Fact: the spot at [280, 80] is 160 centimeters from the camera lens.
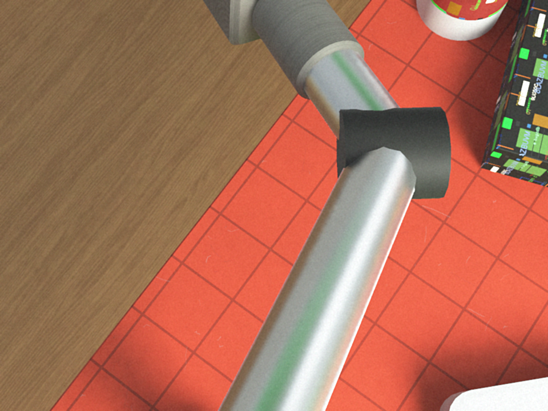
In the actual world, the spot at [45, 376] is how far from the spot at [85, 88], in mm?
600 mm.
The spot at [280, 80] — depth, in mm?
1600 mm.
